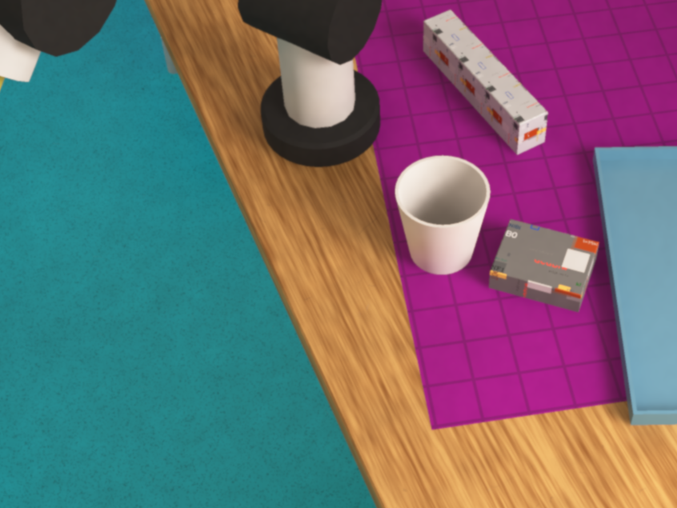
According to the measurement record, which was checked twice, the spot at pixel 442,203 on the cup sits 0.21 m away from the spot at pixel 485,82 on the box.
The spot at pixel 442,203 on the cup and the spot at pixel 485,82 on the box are 0.21 m apart.
